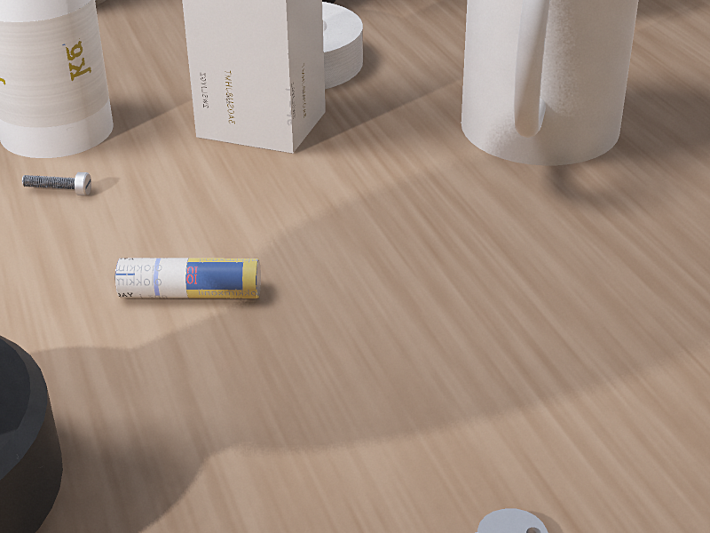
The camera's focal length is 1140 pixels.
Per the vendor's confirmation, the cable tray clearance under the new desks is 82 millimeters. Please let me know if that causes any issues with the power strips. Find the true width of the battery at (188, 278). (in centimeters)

The battery at (188, 278) has a width of 1.4 centimeters.

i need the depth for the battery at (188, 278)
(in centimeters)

The z-distance from the camera to the battery at (188, 278) is 40.1 centimeters.

